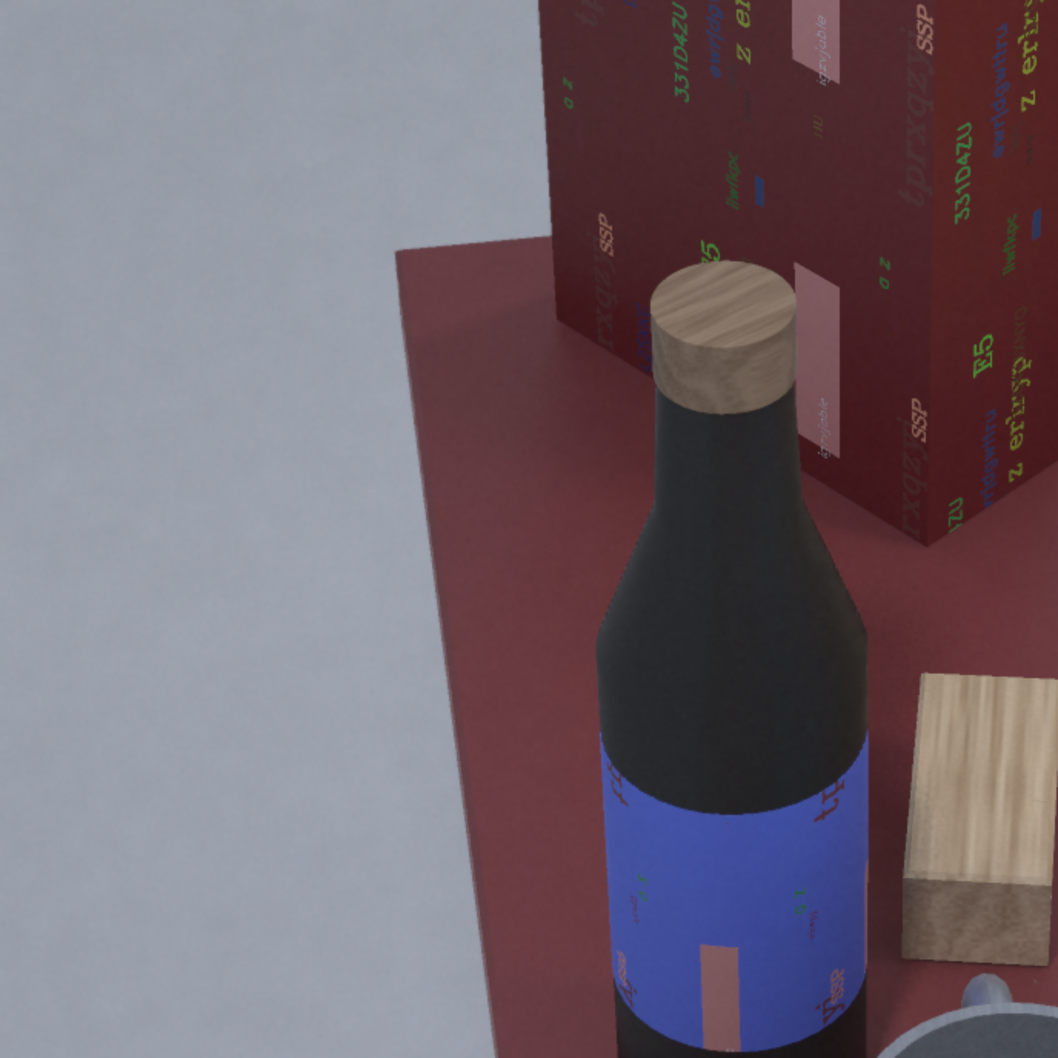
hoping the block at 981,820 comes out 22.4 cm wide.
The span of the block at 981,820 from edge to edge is 3.6 cm.
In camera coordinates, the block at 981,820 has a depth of 99.5 cm.
